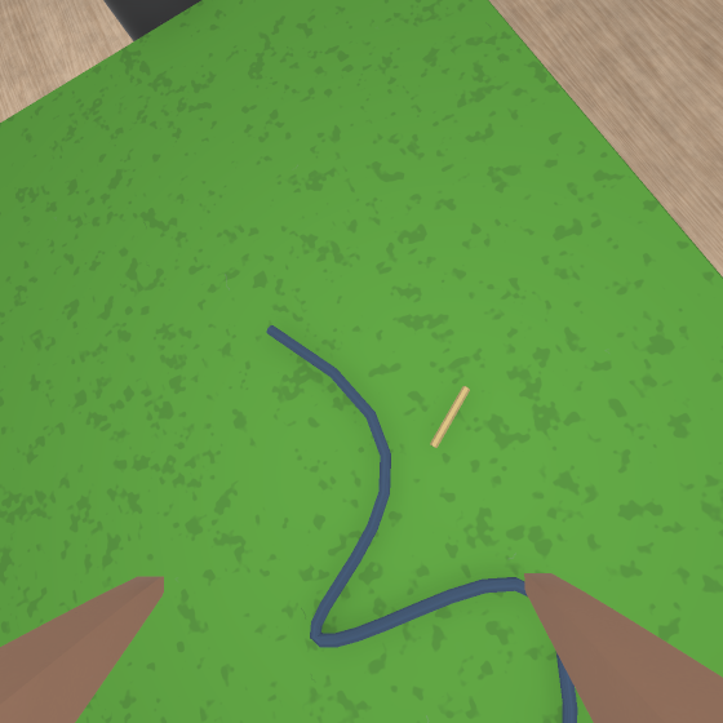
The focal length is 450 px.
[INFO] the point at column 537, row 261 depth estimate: 23.3 centimetres
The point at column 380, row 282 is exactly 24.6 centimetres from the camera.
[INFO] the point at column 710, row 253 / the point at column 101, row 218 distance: 113.4 centimetres
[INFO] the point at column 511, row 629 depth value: 19.8 centimetres
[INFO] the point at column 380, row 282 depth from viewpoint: 24.6 centimetres
